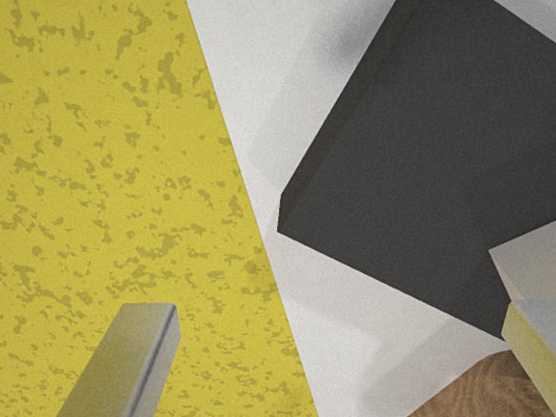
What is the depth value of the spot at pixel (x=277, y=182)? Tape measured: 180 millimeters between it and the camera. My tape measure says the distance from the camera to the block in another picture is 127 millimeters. 180 millimeters
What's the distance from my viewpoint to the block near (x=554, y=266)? Approximately 128 millimeters
